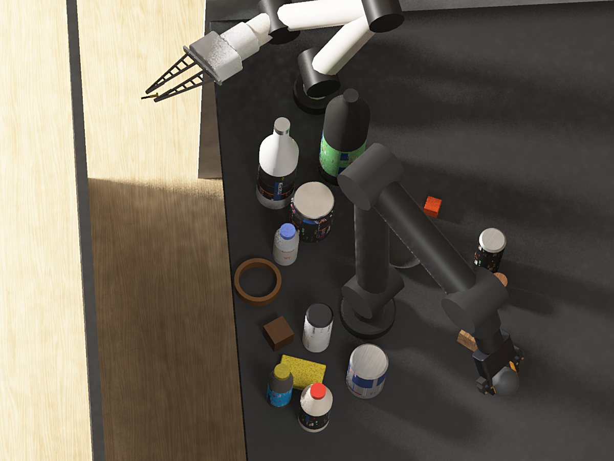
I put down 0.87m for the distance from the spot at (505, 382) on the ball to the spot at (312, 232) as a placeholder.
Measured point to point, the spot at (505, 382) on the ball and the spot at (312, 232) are 0.56m apart.
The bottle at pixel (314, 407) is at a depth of 4.92m.
